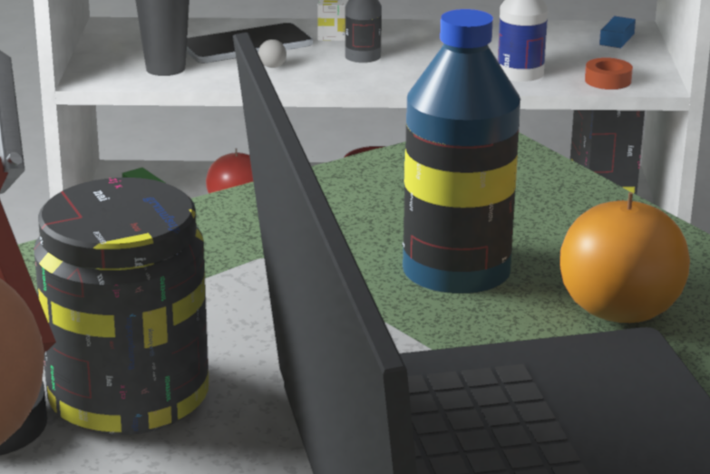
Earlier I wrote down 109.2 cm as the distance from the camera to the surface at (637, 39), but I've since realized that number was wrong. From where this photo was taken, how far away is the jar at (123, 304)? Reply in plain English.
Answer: Roughly 80.6 cm.
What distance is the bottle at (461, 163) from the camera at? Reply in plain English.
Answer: It's 94.9 cm away.
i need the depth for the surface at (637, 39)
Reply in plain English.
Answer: Somewhere near 202.7 cm.
